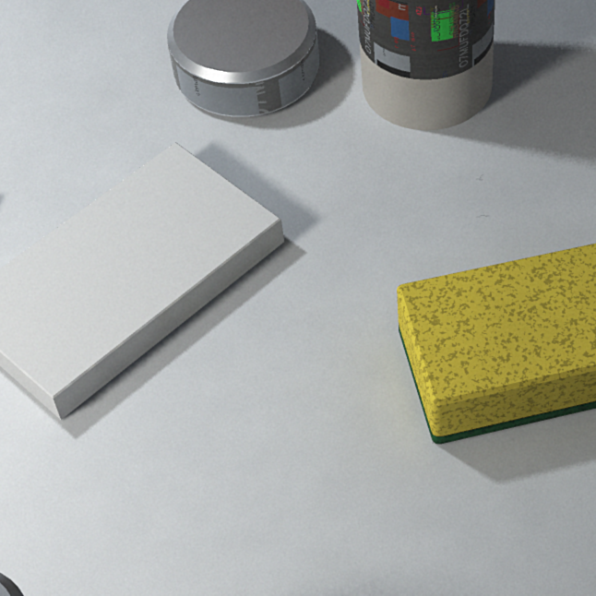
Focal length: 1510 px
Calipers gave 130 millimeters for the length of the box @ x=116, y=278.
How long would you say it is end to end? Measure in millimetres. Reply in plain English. 130 millimeters end to end.
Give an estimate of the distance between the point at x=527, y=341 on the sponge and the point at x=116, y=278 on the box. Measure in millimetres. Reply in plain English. 181 millimeters
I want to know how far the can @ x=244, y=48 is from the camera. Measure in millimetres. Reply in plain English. 721 millimeters from the camera.
